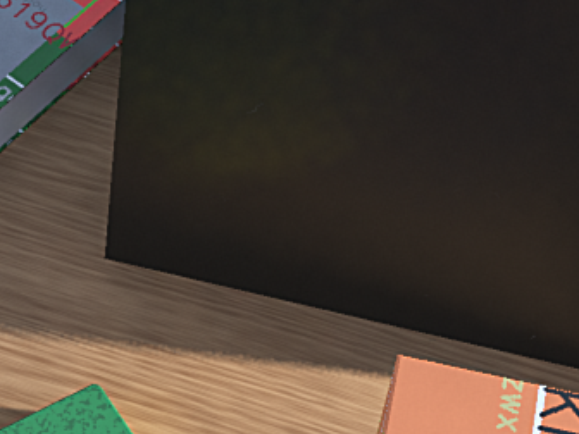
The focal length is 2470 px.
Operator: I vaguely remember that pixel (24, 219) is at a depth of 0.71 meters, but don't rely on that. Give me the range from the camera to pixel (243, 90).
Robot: 0.903 meters
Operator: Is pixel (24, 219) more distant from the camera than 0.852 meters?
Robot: yes
